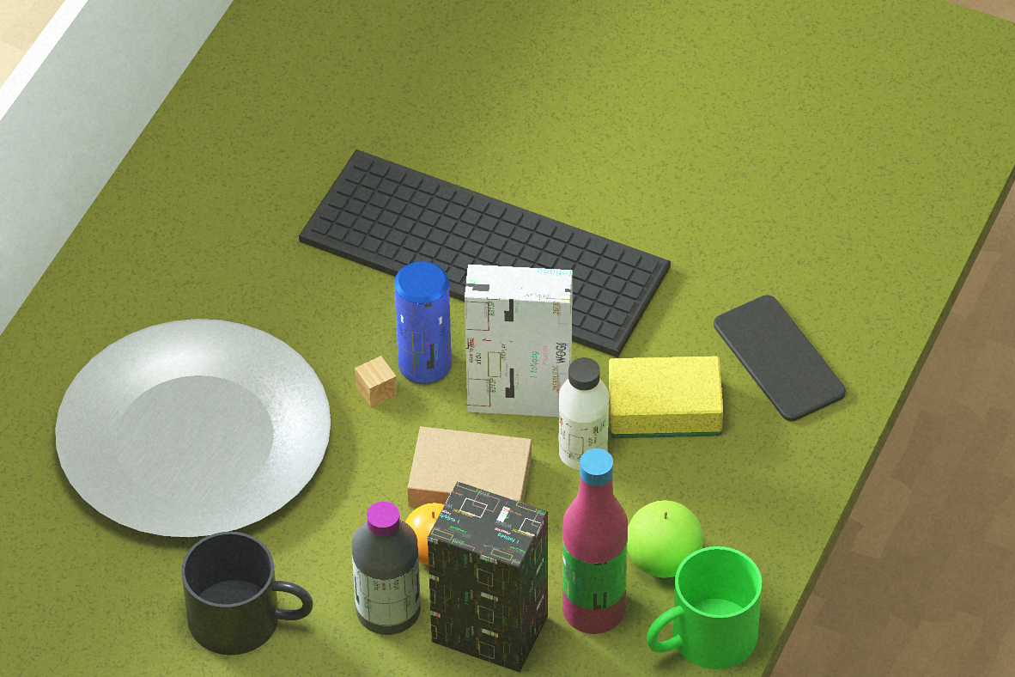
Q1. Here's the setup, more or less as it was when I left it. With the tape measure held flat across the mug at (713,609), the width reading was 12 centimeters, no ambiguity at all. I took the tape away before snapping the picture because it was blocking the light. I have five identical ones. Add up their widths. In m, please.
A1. 0.6 m.

